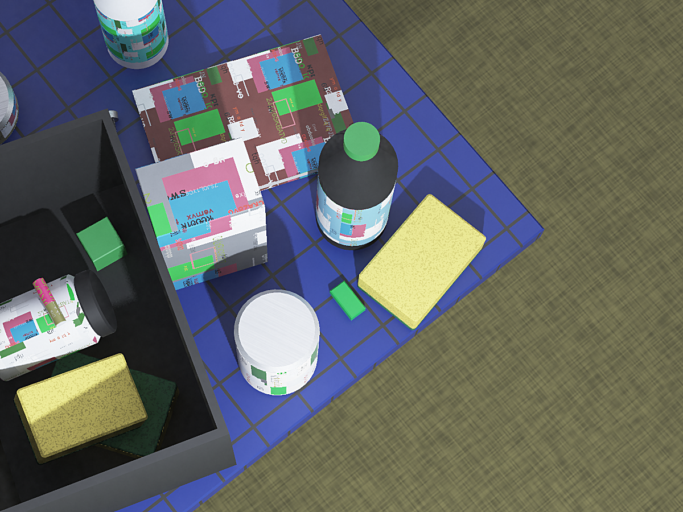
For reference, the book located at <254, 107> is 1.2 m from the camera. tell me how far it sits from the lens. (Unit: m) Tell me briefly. Using the given value, 1.2 m.
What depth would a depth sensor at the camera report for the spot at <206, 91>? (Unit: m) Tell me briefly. Depth: 1.2 m.
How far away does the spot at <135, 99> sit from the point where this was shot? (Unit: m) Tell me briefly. 1.2 m from the camera.
